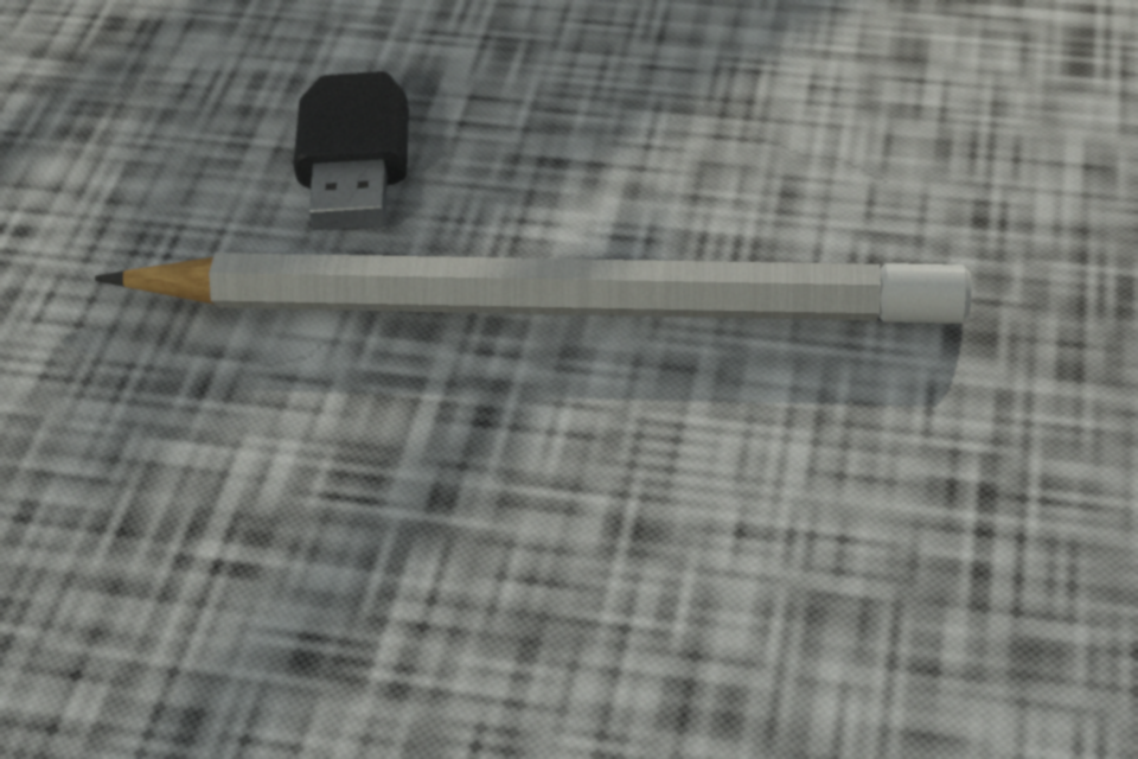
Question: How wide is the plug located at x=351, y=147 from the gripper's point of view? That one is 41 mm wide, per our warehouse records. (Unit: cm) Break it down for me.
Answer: Real size ≈ 4.1 cm (given)
No estimate is needed, so the answer is 4.1 cm.
